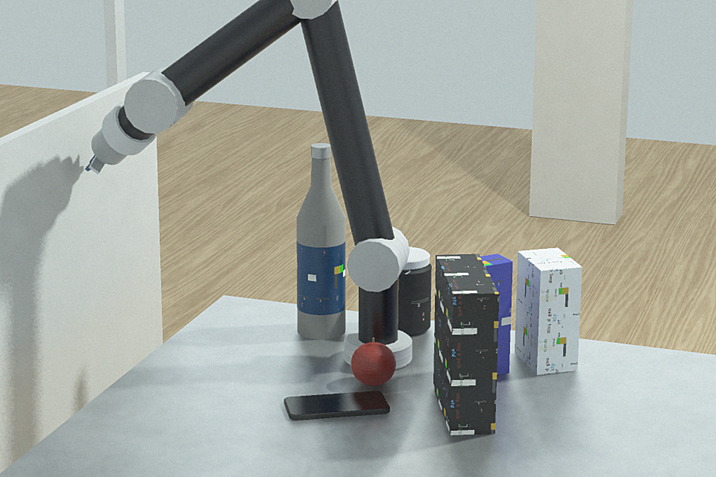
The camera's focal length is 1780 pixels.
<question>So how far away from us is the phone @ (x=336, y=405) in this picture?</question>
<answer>2.49 meters</answer>
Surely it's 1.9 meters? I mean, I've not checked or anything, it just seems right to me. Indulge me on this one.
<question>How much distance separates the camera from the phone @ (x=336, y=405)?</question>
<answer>2.49 meters</answer>
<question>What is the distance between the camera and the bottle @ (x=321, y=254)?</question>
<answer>2.72 meters</answer>
